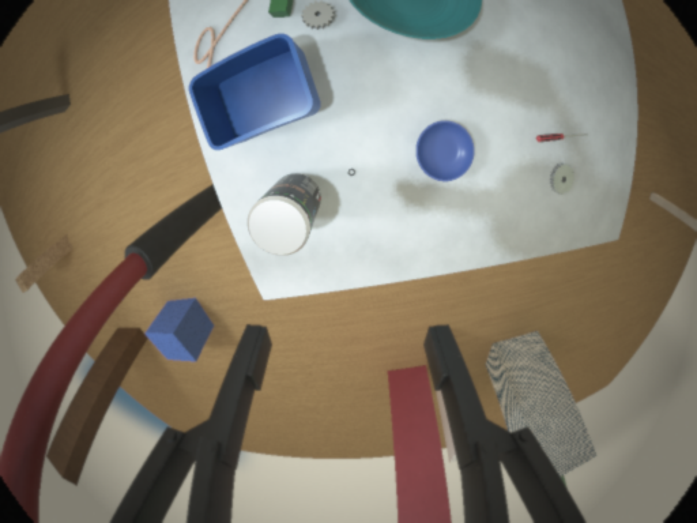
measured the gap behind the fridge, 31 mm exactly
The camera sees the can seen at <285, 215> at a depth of 261 mm.
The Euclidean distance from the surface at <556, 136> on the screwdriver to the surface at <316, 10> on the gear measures 393 mm.
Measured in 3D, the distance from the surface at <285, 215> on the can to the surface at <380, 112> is 187 mm.
